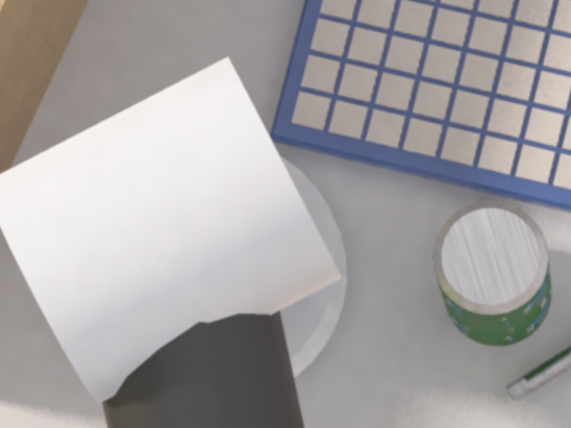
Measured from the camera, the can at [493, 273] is 1.79 m away.
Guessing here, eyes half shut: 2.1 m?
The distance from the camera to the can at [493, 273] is 1.79 m.
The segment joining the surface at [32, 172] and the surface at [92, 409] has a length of 0.46 m.
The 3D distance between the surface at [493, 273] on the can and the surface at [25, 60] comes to 0.26 m.
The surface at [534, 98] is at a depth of 1.92 m.
